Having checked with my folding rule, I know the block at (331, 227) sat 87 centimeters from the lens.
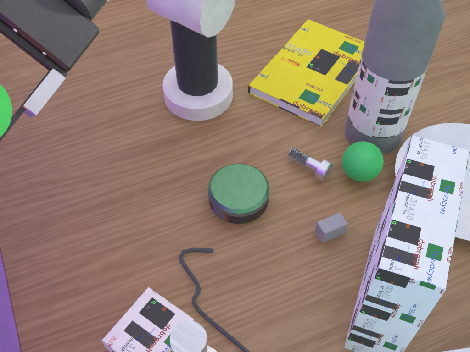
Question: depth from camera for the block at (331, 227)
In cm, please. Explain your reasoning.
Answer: Depth = 87.0 cm, as given
There's nothing to calculate: the depth is 87.0 cm.
